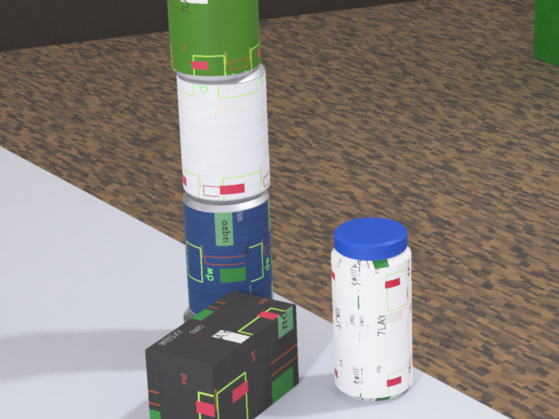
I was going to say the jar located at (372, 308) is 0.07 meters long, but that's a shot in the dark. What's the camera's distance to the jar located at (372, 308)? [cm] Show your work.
Real span ≈ 15.1 cm
Edge pixels: (370, 217), (373, 400)
Span in the image = √((373 - 370)² + (400 - 217)²) = 183 px
Focal length ≈ 1940 px
Depth = focal length × real span / span in the image = 1940 × 15.1 / 183 = 160.1 cm
